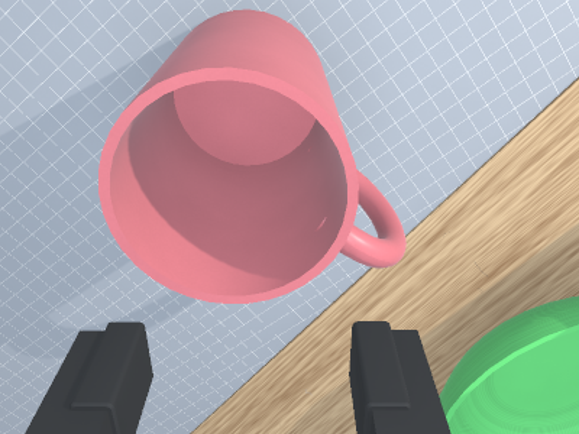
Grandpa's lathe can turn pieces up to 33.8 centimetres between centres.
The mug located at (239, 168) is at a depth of 24.8 centimetres.
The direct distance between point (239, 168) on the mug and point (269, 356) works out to 12.1 centimetres.
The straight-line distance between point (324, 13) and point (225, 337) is 17.8 centimetres.
